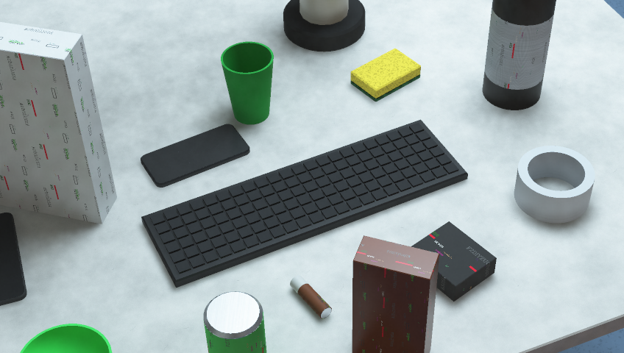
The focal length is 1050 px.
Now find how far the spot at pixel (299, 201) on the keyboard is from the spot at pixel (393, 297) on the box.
Approximately 30.3 centimeters.
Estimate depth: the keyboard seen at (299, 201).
Approximately 142.4 centimeters.
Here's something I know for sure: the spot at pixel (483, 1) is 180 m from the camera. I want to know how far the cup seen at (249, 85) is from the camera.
Approximately 150.3 centimeters.
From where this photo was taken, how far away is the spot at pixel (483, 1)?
Roughly 178.2 centimeters. The 180 m figure must have the wrong number or unit.
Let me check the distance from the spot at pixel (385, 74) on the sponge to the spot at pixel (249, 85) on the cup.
Approximately 22.8 centimeters.
